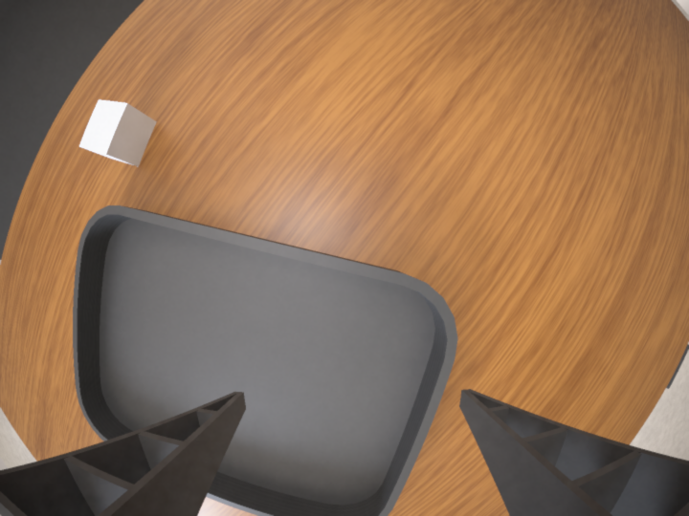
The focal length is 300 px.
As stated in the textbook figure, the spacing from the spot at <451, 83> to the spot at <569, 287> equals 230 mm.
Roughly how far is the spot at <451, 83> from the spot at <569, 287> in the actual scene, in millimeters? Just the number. 230
